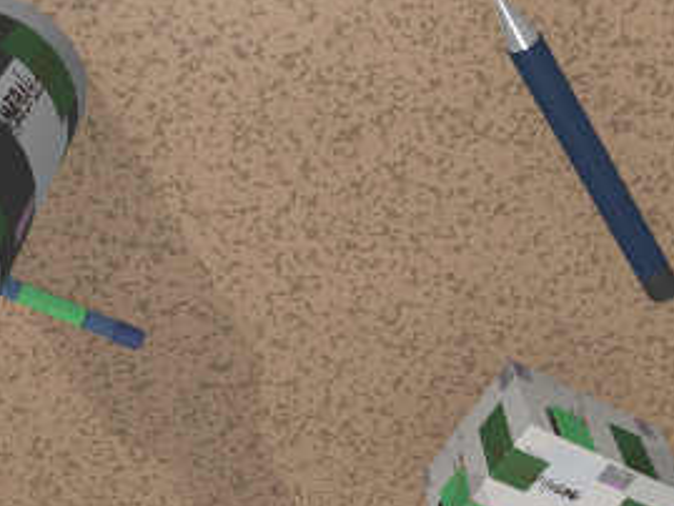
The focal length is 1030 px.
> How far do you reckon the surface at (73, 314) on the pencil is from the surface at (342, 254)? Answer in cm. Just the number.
9.1
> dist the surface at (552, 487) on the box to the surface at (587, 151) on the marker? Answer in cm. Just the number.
11.4
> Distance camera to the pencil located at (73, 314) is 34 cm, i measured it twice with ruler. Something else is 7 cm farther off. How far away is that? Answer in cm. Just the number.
41
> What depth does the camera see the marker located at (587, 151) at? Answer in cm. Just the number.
31.2
